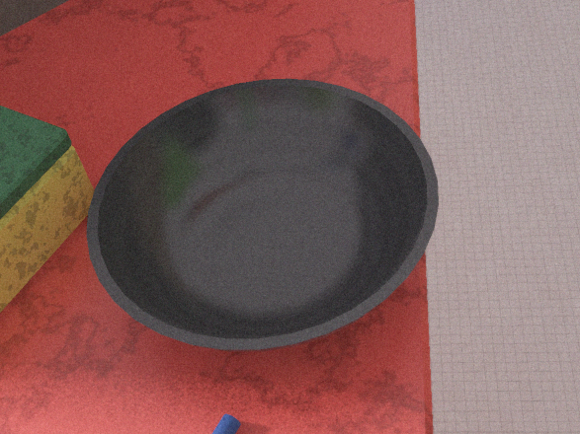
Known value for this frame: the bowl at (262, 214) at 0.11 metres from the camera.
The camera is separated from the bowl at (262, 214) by 0.11 metres.
